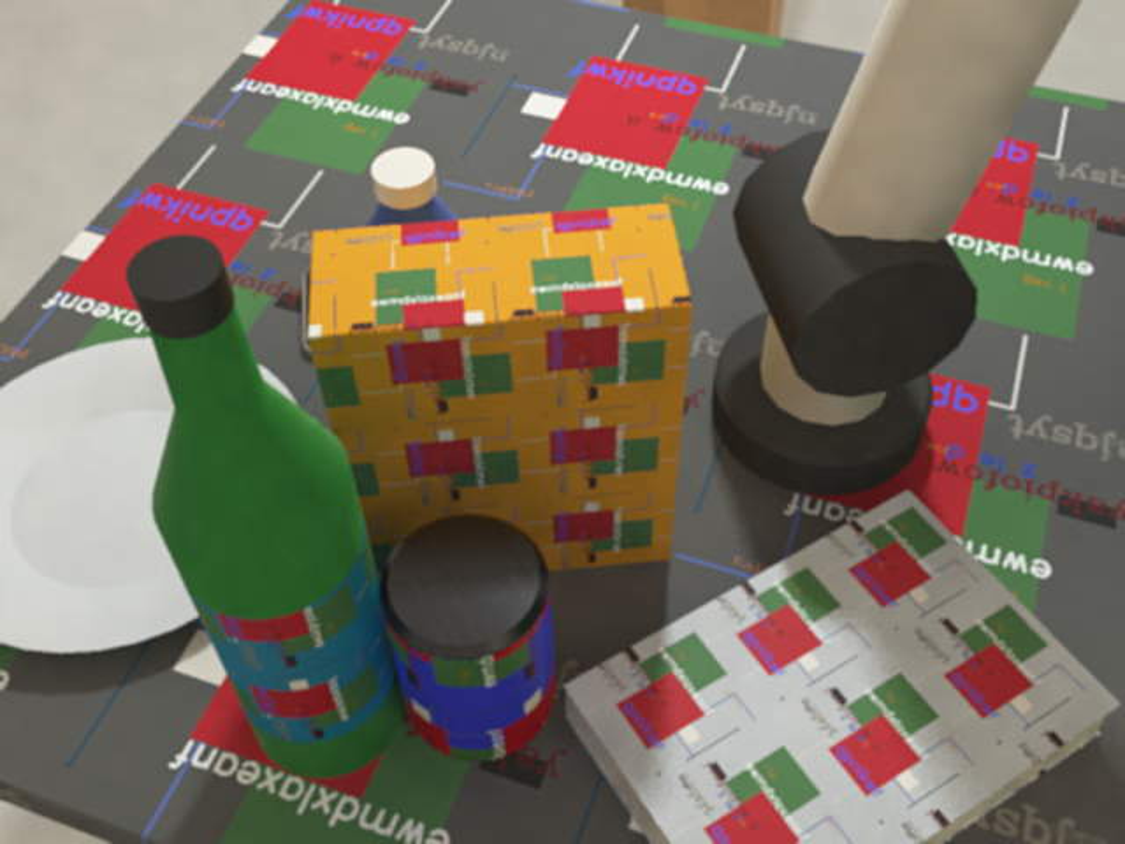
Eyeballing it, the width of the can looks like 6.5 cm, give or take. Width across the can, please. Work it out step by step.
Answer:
Distance from the camera ≈ 53.9 cm
Edges: (391, 641), (551, 633)
Size in pixels = √((551 − 391)² + (641 − 633)²) = 160 px
Focal length ≈ 1240 px
Physical size = distance from the camera × size in pixels ÷ focal length = 53.9 × 160 ÷ 1240 = 7.0 cm
